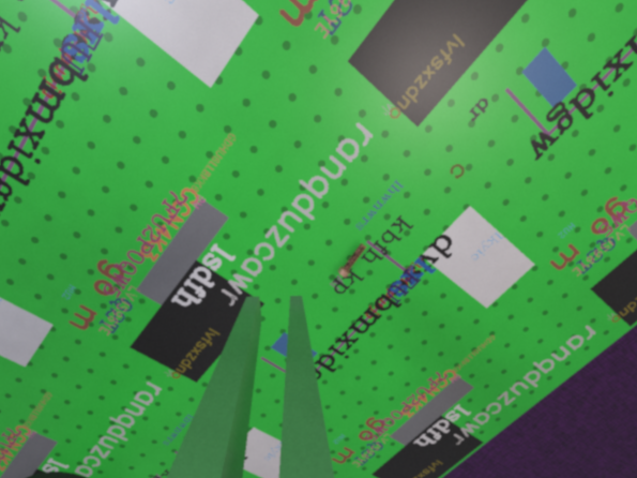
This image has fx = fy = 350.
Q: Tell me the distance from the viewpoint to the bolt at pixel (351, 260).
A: 24.7 cm
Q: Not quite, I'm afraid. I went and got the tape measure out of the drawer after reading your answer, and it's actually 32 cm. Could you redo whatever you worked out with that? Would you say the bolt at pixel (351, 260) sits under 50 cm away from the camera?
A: Yes
